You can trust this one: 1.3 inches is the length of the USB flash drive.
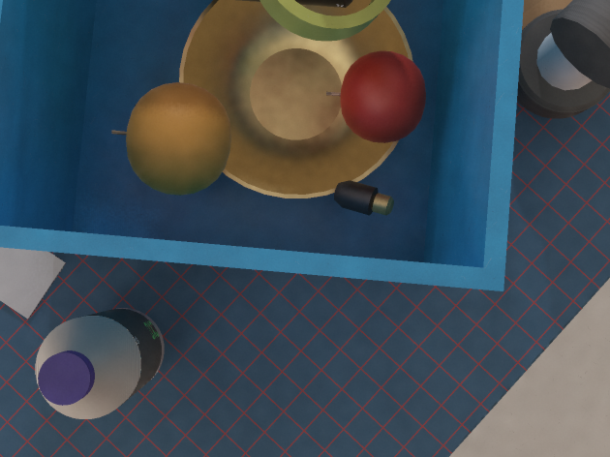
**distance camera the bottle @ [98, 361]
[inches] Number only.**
21.5

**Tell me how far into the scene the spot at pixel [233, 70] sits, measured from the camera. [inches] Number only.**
27.8

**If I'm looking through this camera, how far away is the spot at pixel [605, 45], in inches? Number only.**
21.4

